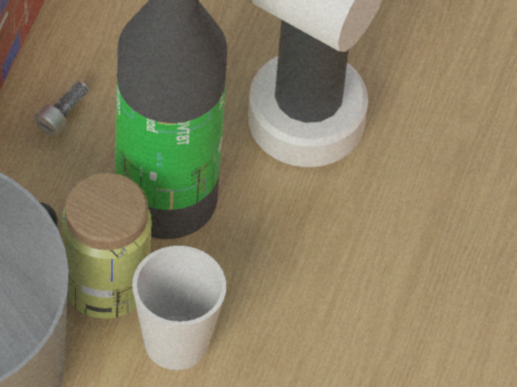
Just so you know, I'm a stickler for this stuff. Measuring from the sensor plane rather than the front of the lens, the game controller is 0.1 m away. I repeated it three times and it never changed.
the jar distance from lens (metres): 2.32
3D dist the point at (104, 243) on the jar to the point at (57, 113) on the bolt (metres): 0.19
